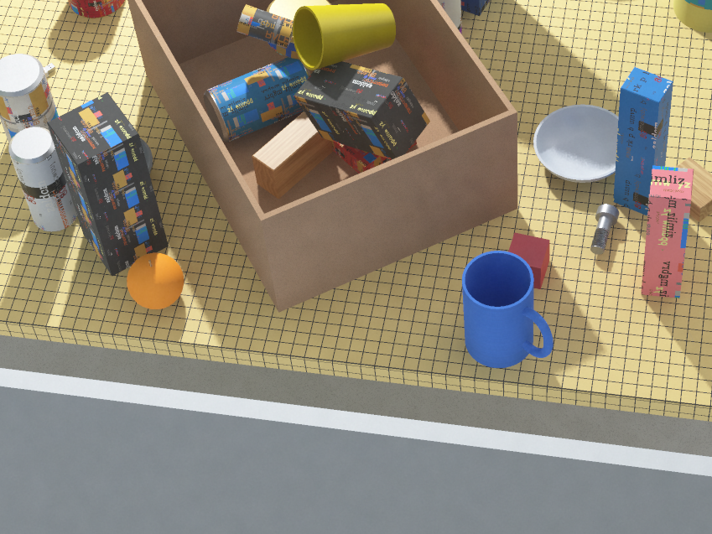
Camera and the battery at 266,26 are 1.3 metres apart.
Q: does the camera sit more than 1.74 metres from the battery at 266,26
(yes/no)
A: no
